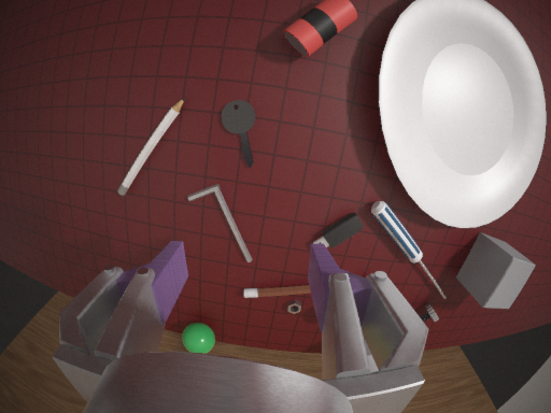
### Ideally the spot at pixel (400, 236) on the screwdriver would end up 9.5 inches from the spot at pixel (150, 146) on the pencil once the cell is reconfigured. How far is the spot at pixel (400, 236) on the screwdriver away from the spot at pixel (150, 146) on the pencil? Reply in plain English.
It's about 8.8 inches.

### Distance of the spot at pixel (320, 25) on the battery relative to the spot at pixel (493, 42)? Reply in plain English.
7.1 inches or so.

